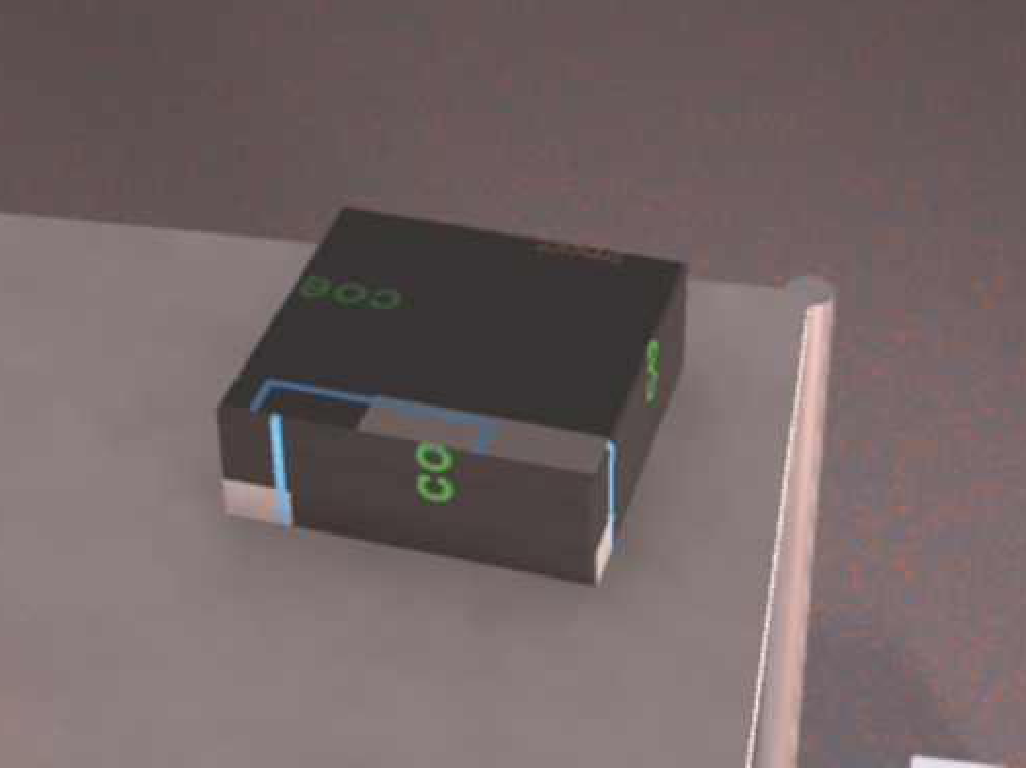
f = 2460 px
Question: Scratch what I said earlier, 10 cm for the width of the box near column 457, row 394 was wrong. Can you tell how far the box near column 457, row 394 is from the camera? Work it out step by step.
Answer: Actual size ≈ 8.3 cm
Edge pixels: (254, 348), (658, 428)
Apparent size = √((658 - 254)² + (428 - 348)²) = 412 px
Distance from the camera = focal length × actual size / apparent size = 2460 × 8.3 / 412 = 49.6 cm
